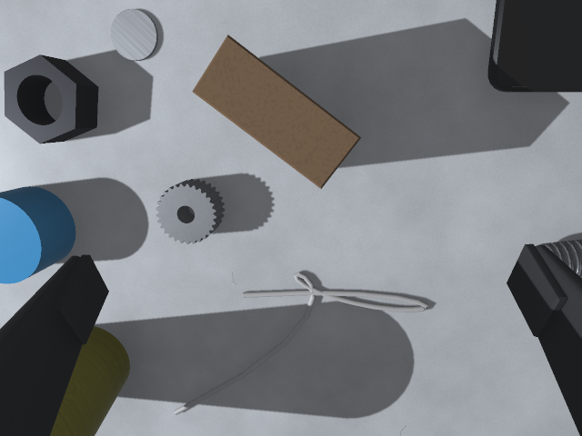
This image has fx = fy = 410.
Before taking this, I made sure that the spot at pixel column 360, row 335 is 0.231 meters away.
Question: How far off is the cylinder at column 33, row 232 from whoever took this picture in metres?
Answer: 0.204

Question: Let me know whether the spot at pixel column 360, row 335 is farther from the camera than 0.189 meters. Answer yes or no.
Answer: Yes.

